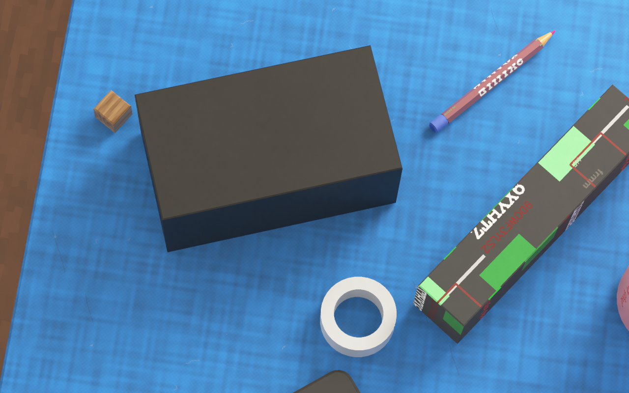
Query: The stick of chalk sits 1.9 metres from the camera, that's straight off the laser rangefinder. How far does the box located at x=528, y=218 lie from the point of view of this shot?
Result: 1.3 metres
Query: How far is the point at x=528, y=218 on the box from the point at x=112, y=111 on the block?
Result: 0.3 metres
